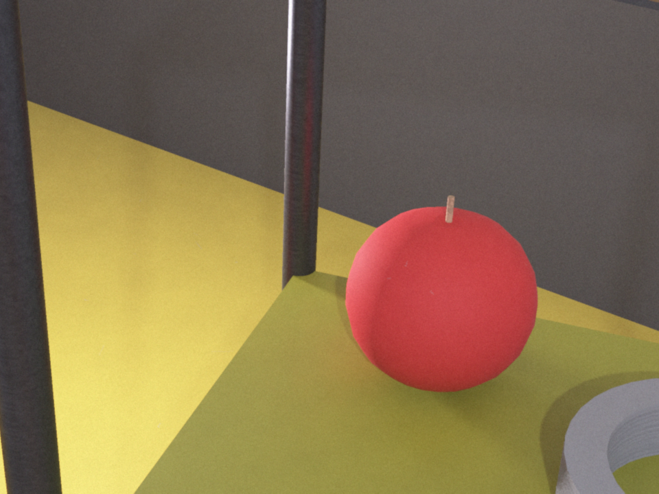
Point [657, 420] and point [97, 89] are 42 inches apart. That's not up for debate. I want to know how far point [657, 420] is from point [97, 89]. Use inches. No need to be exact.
42
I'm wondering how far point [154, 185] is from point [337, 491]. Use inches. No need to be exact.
36
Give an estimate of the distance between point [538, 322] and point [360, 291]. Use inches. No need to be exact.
4
